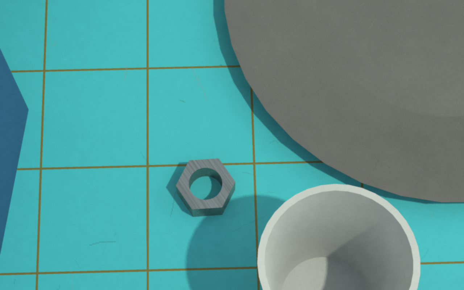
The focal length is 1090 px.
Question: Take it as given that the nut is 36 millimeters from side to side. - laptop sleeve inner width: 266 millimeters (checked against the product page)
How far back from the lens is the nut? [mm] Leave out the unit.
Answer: 675

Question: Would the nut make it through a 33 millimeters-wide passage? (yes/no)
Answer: No

